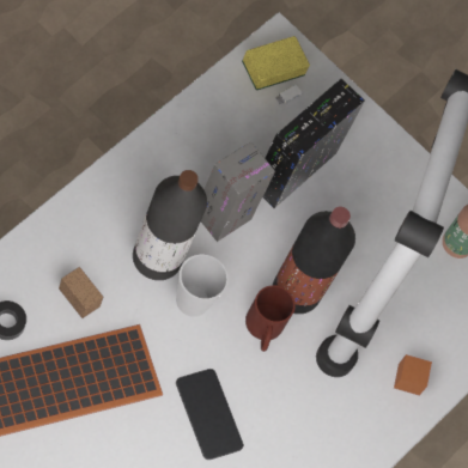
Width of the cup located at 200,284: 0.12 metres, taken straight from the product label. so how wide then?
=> 0.12 metres
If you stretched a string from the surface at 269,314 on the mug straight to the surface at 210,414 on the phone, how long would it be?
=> about 0.25 metres
